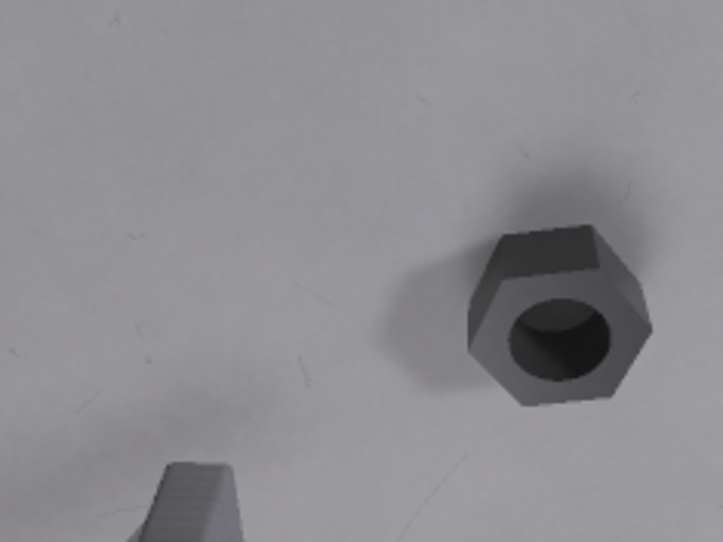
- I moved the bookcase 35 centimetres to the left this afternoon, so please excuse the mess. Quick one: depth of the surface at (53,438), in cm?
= 24
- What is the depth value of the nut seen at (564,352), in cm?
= 20
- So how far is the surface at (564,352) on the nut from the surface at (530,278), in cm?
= 3
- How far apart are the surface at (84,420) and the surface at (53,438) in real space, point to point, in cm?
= 1
